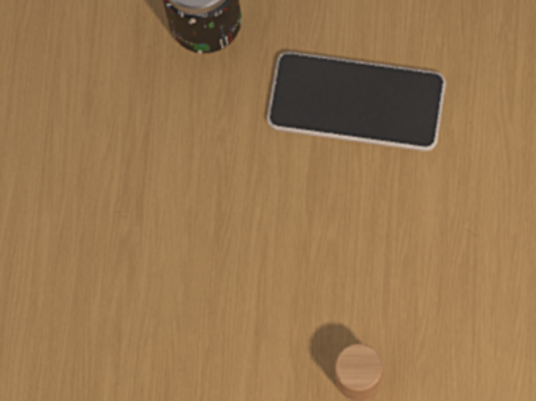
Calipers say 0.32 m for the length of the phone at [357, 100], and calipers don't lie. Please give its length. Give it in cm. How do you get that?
Physical span = 32.0 cm (as stated)
So the length is 32.0 cm.
